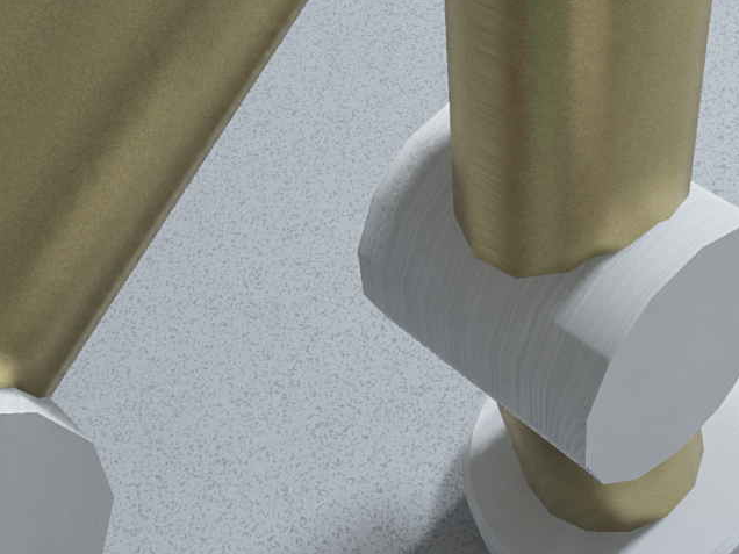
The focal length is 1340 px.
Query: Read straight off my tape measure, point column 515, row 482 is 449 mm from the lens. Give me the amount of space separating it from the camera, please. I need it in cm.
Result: 44.9 centimeters
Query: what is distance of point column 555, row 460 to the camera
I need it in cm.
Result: 39.7 centimeters
